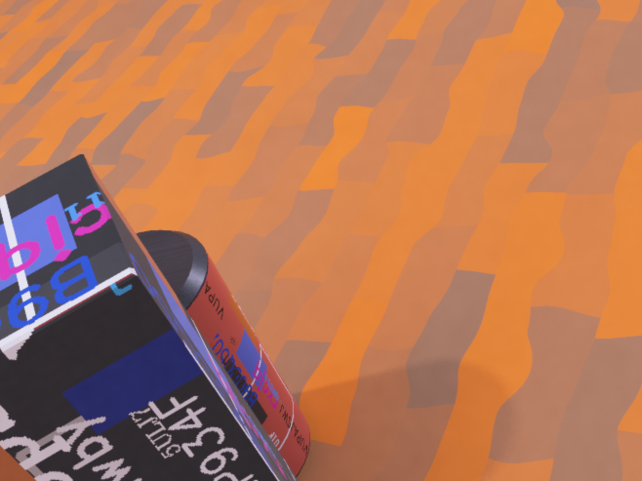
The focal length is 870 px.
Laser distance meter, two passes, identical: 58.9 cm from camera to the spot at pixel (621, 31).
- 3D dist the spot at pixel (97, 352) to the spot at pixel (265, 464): 6.6 cm
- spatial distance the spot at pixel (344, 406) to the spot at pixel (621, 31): 33.5 cm
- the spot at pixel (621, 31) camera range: 58.9 cm
